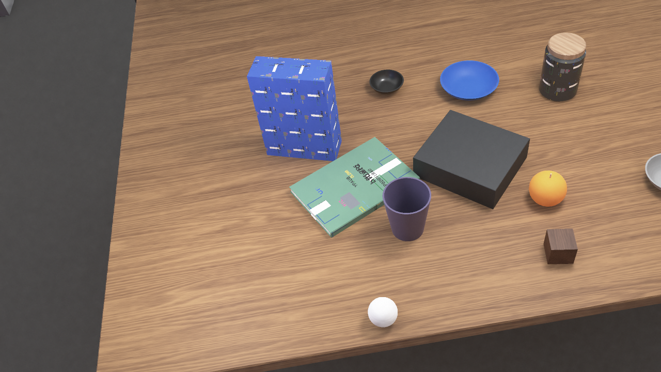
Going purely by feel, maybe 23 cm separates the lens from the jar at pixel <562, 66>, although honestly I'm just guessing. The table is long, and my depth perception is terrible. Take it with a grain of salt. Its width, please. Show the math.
Distance ≈ 136.9 cm
Opposite edges: (543, 62), (581, 71)
Span in pixels = √((581 − 543)² + (71 − 62)²) = 39 px
Focal length ≈ 660 px
Actual span = distance × span in pixels / focal length = 136.9 × 39 / 660 = 8.1 cm
